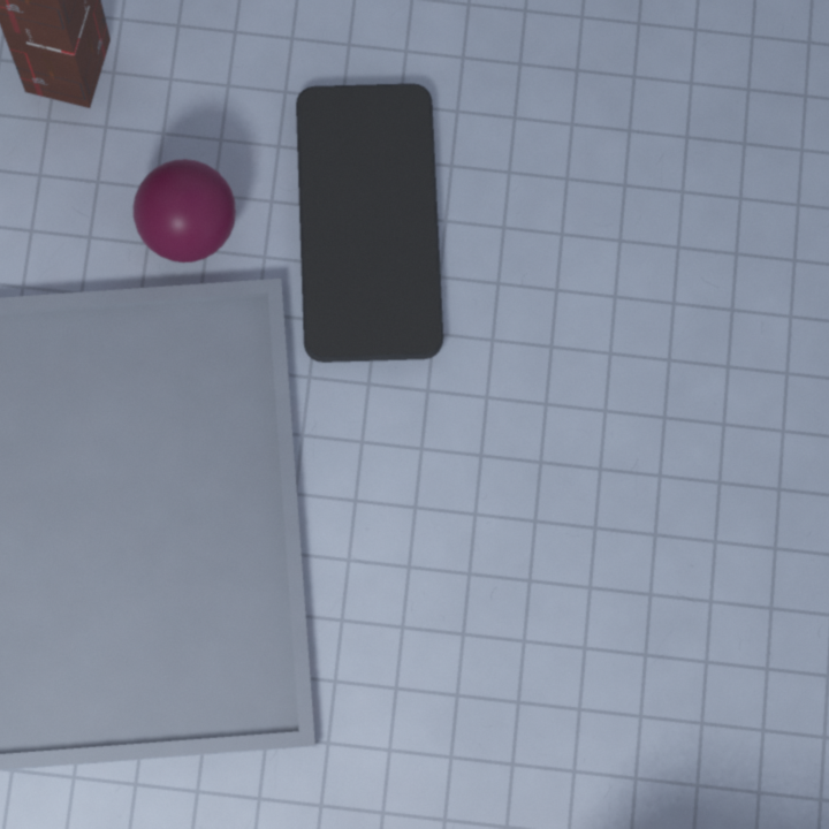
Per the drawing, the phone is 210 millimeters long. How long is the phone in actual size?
210 millimeters
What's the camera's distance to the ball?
1403 millimeters
